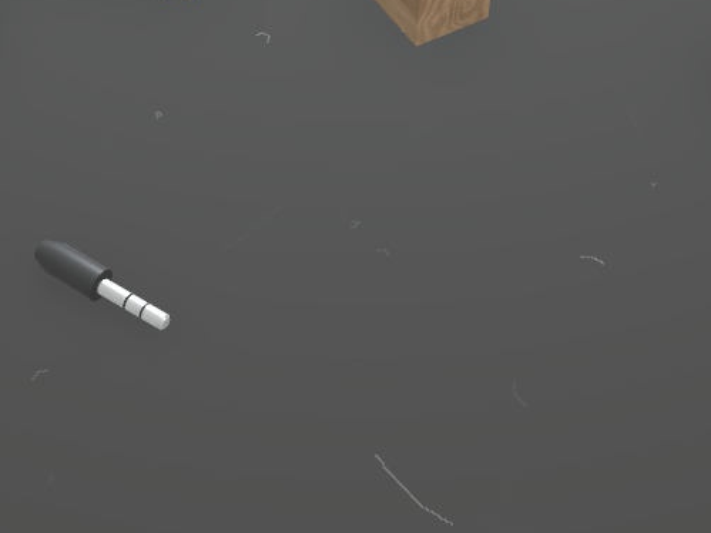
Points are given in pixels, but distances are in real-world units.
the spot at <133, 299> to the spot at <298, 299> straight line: 6.2 centimetres
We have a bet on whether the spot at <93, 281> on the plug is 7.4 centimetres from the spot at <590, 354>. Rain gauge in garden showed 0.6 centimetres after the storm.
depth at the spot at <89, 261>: 118.5 centimetres
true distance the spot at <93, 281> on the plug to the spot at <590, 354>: 18.2 centimetres
